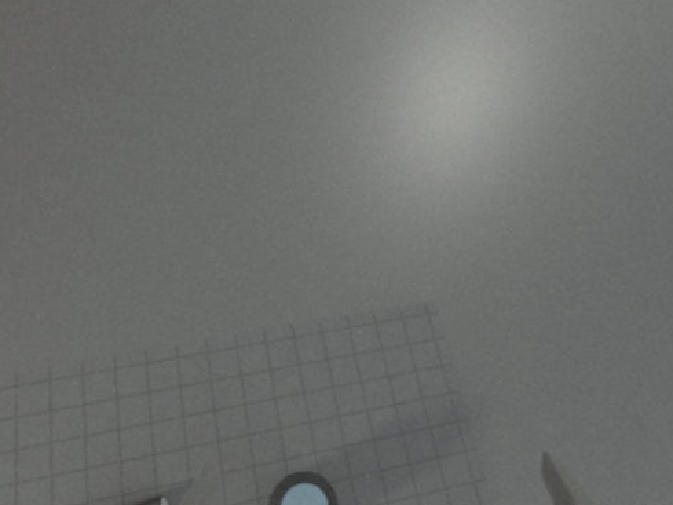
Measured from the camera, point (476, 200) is 576 mm away.
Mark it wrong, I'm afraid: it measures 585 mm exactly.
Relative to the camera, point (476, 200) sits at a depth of 585 mm.
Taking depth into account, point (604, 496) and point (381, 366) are 233 mm apart.
